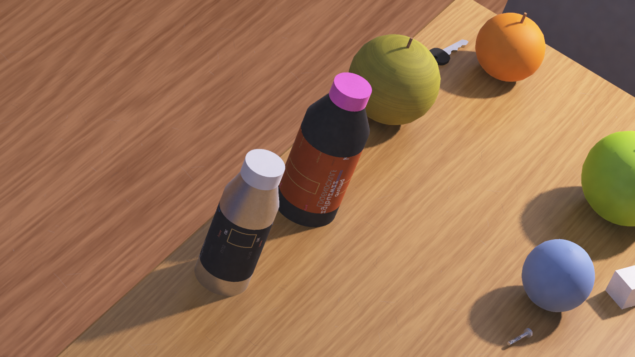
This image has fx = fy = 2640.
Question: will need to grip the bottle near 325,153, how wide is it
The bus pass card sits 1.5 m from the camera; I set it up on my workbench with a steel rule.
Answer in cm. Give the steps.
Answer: Depth: about 201.5 cm
Endpoints: (296, 137), (358, 161)
Size in pixels = sqrt((358 - 296)^2 + (161 - 137)^2) = 66 px
Real size = depth * size in pixels / focal length = 201.5 * 66 / 2640 = 5.0 cm
